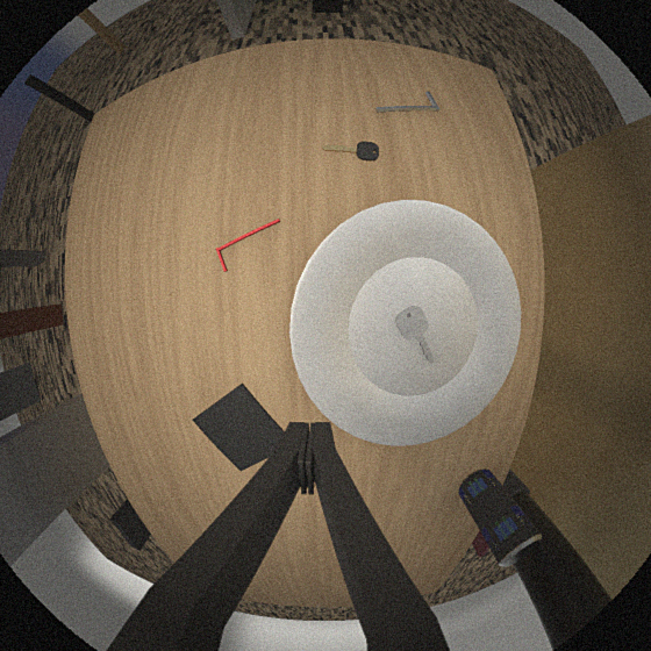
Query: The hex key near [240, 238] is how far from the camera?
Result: ~19.8 cm
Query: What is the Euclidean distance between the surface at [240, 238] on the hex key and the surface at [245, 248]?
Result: ~1 cm
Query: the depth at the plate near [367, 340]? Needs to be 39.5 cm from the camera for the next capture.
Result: ~21 cm
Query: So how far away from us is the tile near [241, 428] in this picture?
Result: ~22.6 cm
